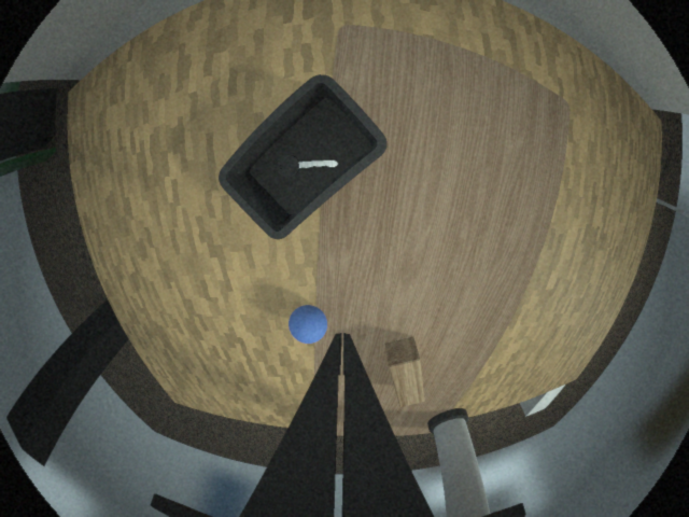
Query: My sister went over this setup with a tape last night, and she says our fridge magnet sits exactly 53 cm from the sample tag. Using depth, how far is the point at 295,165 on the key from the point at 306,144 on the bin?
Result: 2.1 cm
